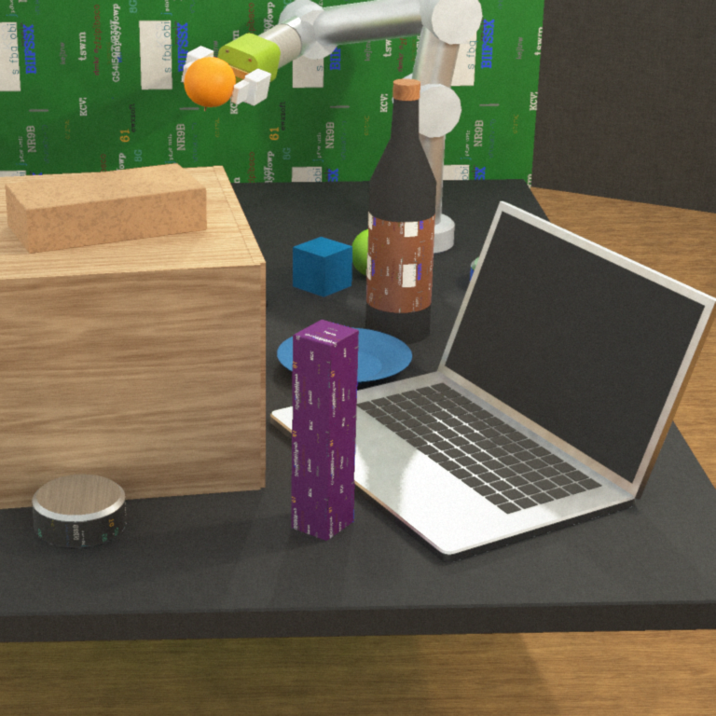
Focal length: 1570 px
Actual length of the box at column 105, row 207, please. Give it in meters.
around 0.19 m
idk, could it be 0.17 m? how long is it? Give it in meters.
around 0.19 m
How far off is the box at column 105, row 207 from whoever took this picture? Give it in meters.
around 1.46 m
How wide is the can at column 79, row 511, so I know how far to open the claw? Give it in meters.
around 0.08 m
